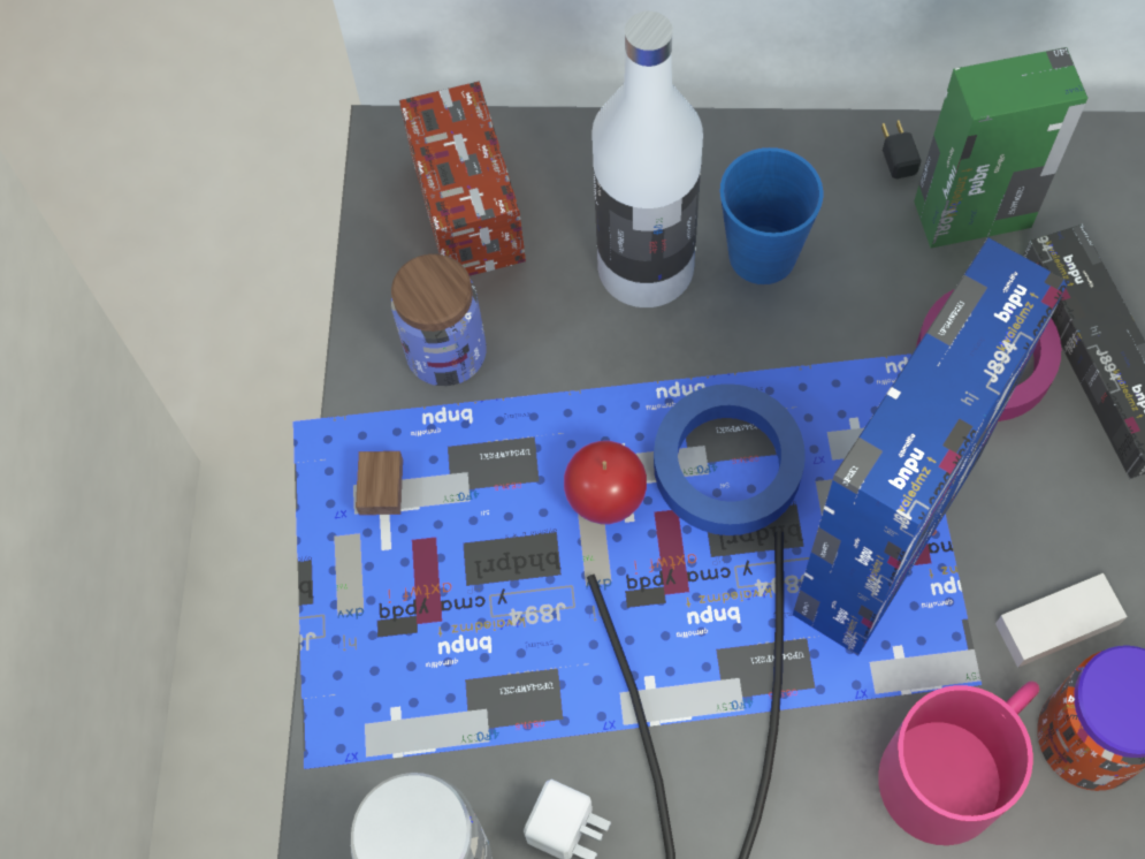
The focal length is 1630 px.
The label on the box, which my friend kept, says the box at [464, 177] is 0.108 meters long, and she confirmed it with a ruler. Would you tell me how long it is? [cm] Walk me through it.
Physical size = 10.8 cm, as given
There's nothing to calculate: the length is 10.8 cm.
